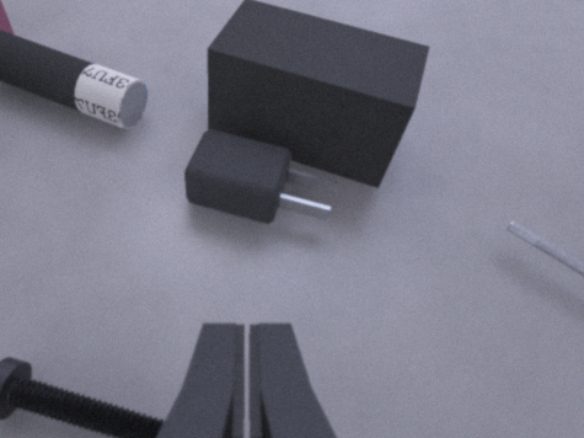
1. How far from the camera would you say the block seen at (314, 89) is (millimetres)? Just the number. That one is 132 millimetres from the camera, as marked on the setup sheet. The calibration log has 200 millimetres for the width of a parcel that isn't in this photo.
132
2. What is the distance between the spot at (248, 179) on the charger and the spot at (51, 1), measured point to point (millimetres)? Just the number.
144
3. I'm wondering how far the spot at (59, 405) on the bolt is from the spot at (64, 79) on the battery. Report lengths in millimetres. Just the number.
103
